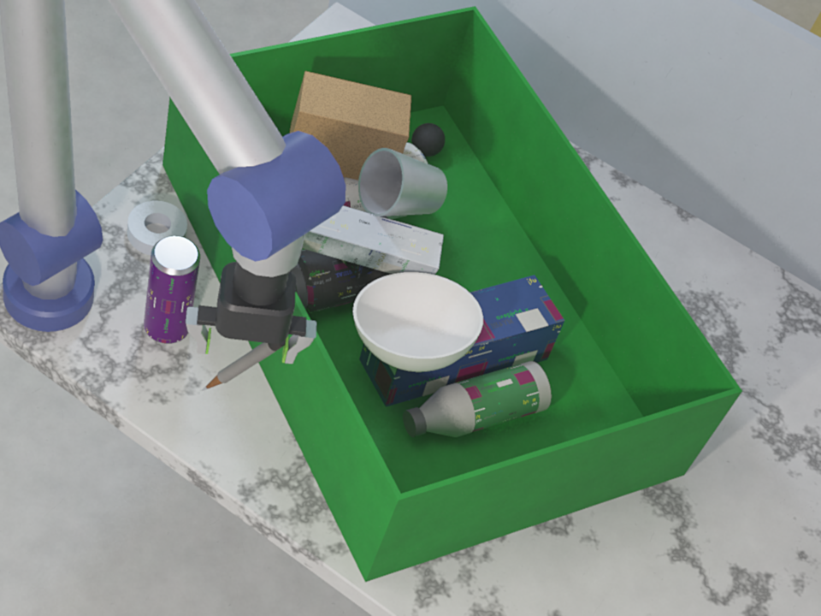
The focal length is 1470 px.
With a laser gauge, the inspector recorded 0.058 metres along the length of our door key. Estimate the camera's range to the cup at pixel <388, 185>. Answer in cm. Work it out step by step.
Real size ≈ 9.7 cm
Opposite edges: (358, 182), (445, 182)
Size in pixels = 445 - 358 = 87 px
Depth = focal length · real size / size in pixels = 1470 · 9.7 / 87 = 163.9 cm
